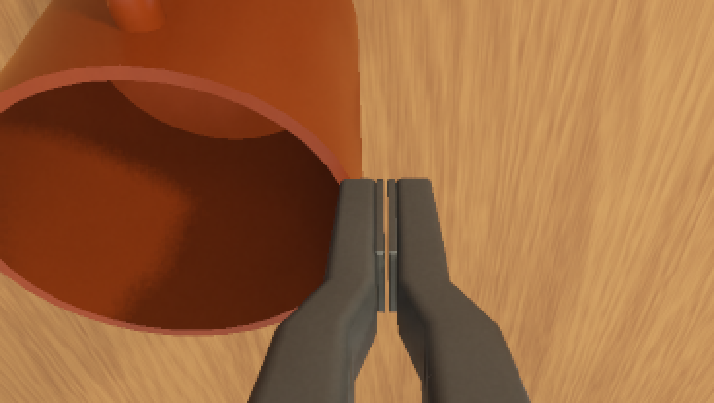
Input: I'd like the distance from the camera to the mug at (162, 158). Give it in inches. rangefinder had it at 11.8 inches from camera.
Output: 11.8
